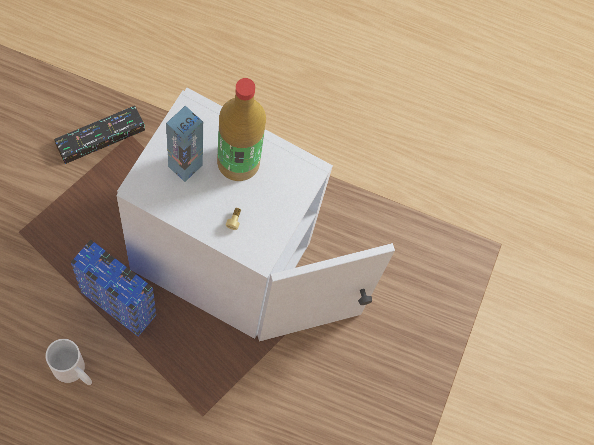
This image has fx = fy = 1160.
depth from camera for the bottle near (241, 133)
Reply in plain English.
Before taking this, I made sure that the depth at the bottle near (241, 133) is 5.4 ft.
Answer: Relative to the camera, the bottle near (241, 133) sits at a depth of 5.4 ft.
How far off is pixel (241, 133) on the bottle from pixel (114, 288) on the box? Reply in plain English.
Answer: The direct distance between pixel (114, 288) on the box and pixel (241, 133) on the bottle works out to 1.5 ft.
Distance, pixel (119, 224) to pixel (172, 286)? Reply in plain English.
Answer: Pixel (119, 224) and pixel (172, 286) are 0.6 ft apart.
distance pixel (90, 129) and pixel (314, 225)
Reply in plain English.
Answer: Between pixel (90, 129) and pixel (314, 225), the distance is 1.6 ft.
